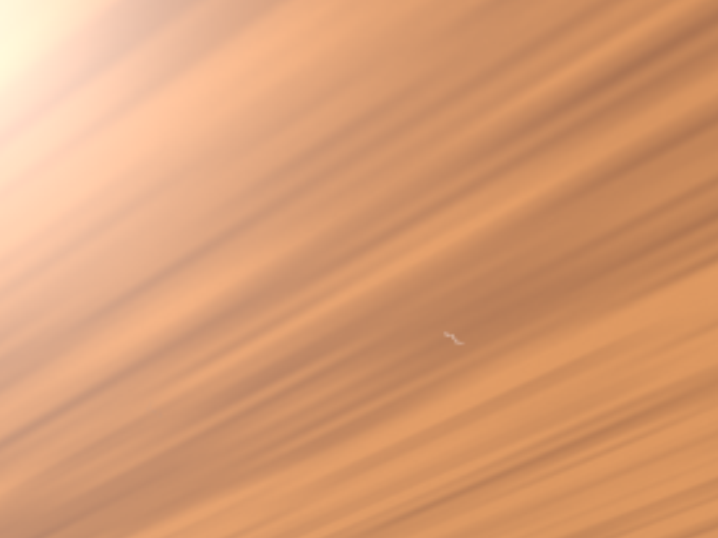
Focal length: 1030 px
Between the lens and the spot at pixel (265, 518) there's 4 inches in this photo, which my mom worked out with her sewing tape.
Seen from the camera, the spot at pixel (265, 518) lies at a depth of 4 inches.
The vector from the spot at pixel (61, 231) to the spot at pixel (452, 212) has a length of 1 inch.
